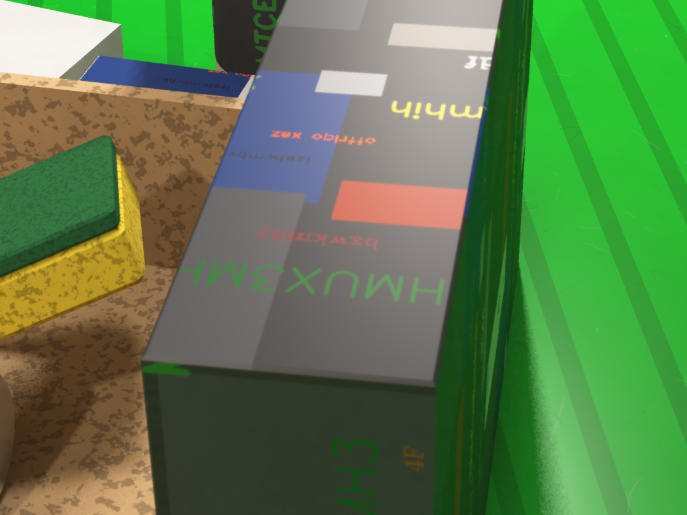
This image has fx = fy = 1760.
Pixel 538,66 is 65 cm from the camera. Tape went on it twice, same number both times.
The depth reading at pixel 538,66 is 65 cm.
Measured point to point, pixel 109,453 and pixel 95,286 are 6.9 cm apart.
